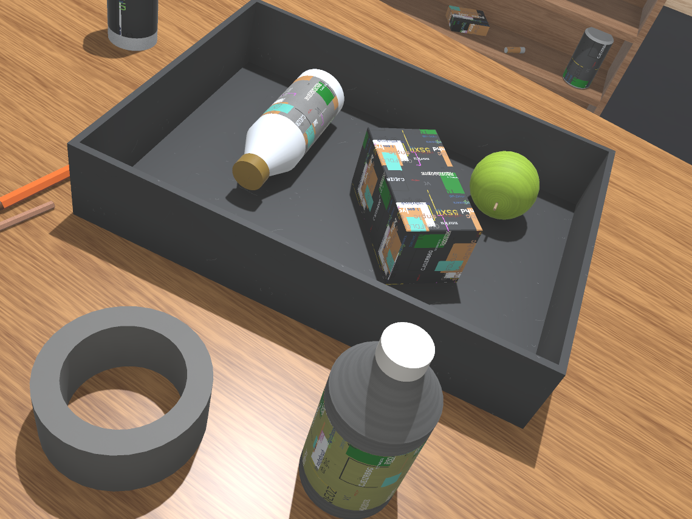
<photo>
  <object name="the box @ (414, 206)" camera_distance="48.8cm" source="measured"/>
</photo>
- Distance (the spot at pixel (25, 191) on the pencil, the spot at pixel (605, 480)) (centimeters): 42.9
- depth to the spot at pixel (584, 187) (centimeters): 61.1
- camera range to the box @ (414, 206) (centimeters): 48.8
